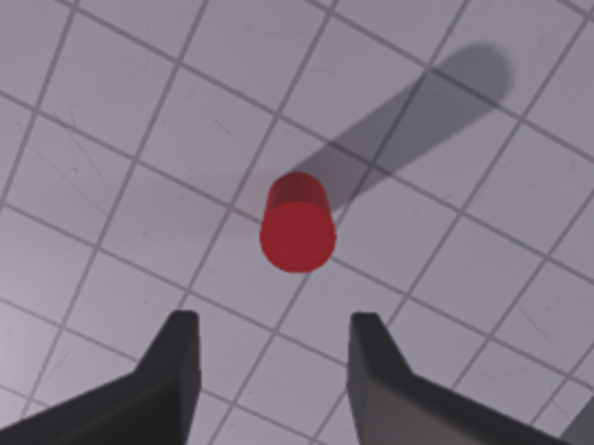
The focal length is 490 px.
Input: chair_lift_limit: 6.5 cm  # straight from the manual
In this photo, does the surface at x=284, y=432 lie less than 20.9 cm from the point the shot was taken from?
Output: No.
